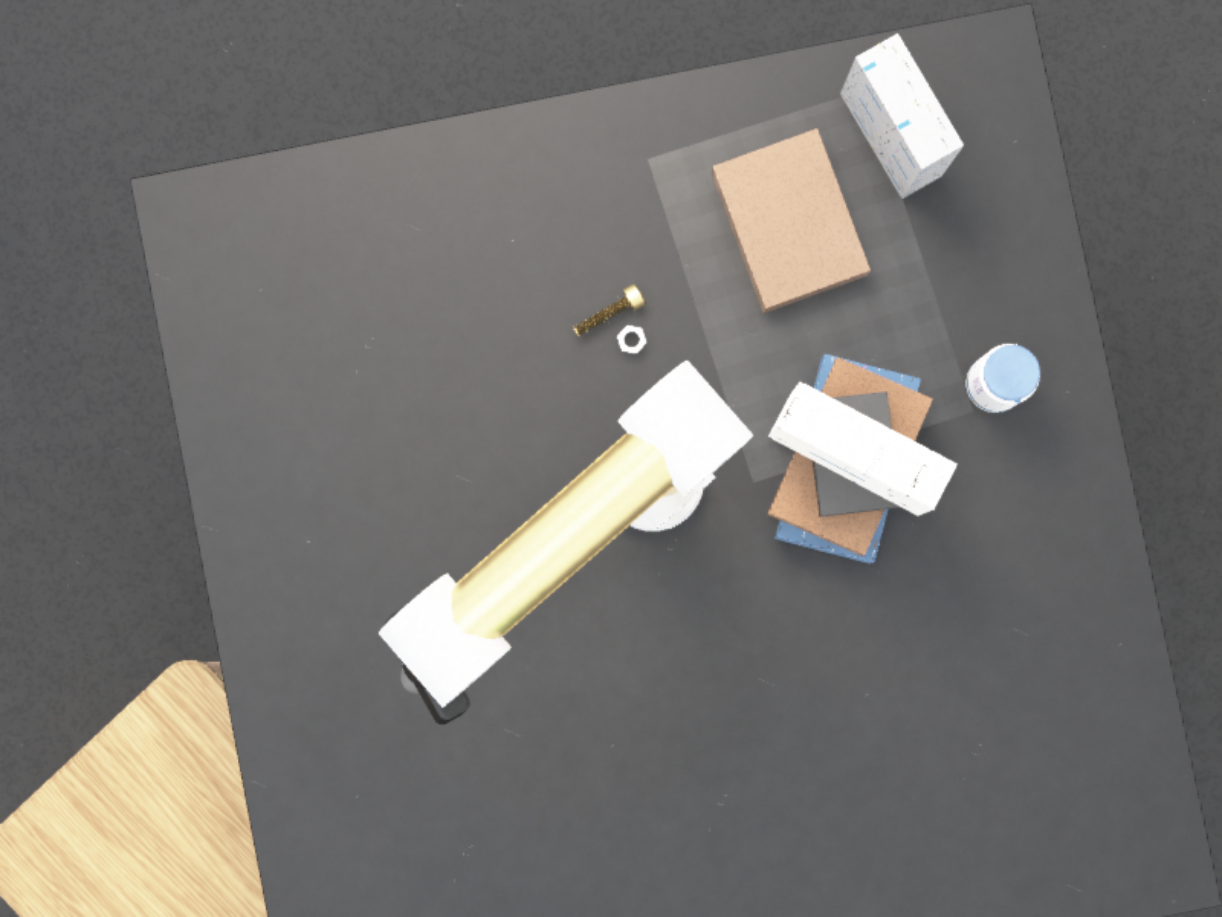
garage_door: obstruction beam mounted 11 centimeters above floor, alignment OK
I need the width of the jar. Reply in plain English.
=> It's about 7 centimeters across.
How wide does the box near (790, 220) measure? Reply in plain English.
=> Approximately 14 centimeters.
